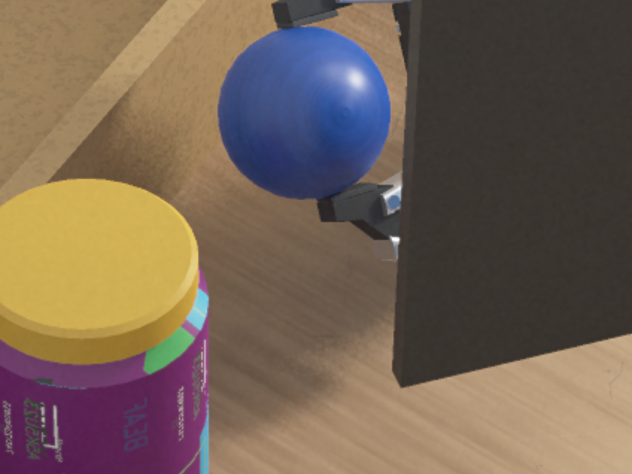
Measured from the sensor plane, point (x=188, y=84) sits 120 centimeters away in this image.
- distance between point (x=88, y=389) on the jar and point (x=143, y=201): 6 centimeters
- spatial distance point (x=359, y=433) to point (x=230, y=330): 6 centimeters
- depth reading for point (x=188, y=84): 120 centimeters
